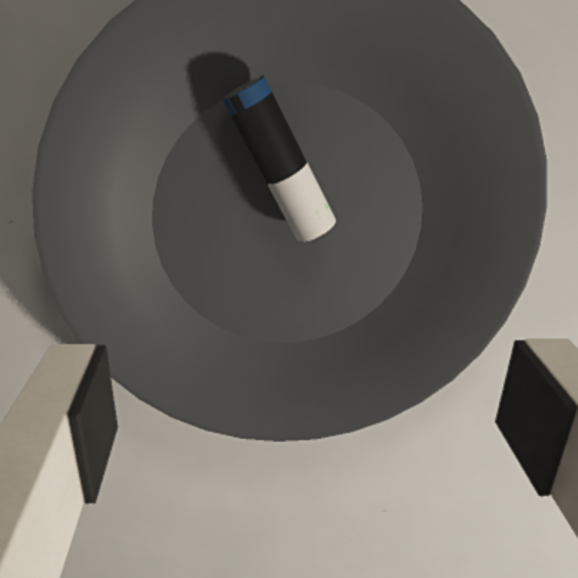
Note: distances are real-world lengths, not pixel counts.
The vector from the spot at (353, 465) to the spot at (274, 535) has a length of 0.07 meters.
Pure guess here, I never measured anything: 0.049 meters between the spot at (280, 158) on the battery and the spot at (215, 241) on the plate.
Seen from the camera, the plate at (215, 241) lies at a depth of 0.262 meters.
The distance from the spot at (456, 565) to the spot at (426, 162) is 0.26 meters.
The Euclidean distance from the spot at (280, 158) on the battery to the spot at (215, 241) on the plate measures 0.053 meters.
